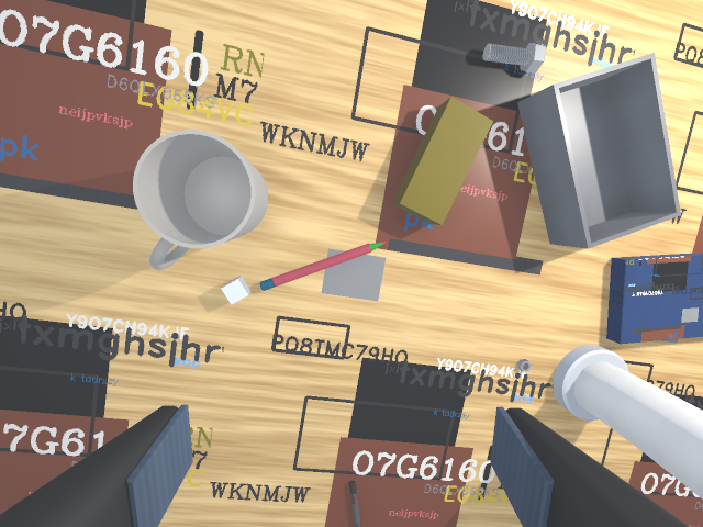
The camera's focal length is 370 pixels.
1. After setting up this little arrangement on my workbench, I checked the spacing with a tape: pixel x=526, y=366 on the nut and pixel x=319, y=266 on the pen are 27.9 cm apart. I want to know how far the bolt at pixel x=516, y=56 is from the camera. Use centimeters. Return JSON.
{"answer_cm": 38.1}
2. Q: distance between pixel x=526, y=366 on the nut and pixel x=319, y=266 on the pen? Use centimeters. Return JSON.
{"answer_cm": 27.9}
